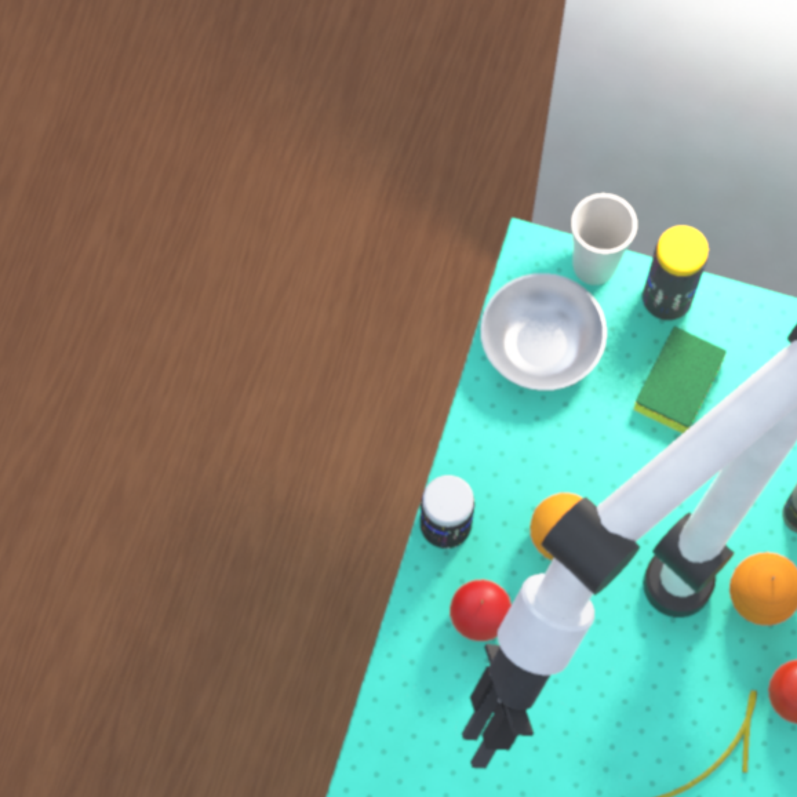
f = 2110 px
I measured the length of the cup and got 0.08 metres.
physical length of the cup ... 0.08 metres
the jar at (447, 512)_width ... 0.04 metres
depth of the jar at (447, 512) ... 1.81 metres
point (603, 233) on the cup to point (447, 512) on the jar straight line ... 0.32 metres
